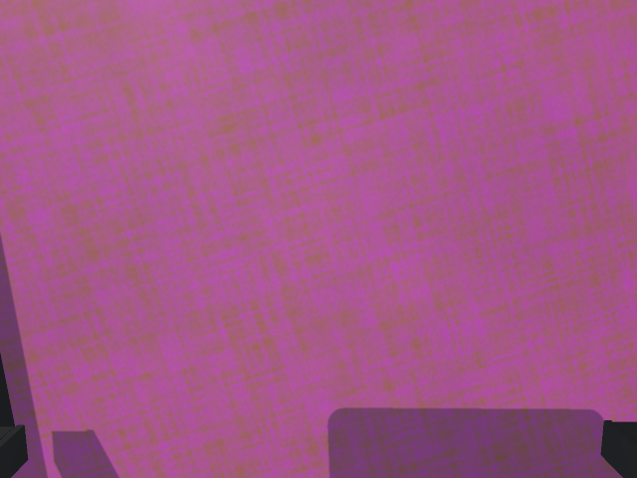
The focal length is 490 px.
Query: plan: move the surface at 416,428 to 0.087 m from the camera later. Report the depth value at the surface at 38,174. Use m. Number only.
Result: 0.096
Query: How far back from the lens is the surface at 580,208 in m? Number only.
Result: 0.103
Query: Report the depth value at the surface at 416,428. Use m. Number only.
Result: 0.107
